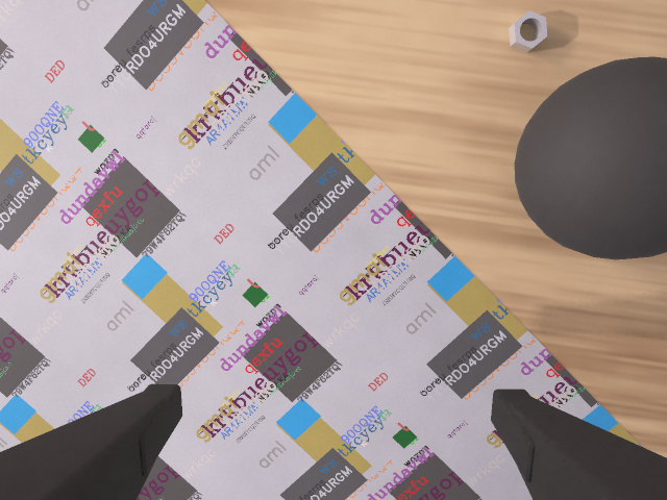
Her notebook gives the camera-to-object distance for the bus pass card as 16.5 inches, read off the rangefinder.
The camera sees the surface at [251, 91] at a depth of 5.7 inches.
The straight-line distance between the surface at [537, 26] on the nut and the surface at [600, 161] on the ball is 2.4 inches.
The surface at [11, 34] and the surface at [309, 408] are 6.5 inches apart.
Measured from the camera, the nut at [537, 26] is 5.3 inches away.
